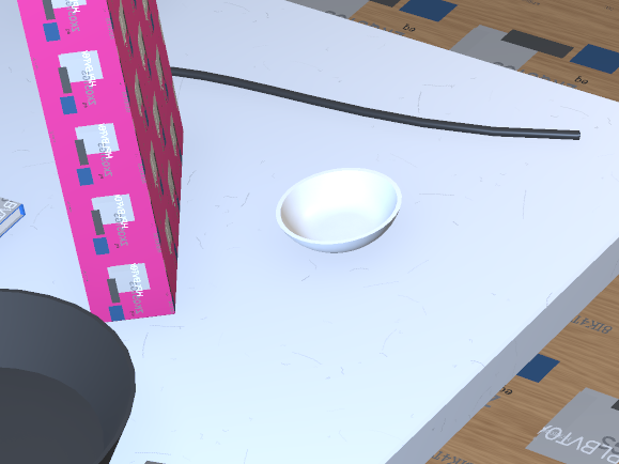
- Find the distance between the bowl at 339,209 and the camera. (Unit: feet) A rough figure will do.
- About 8 feet.
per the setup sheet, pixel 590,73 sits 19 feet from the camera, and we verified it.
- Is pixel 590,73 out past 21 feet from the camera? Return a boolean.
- False
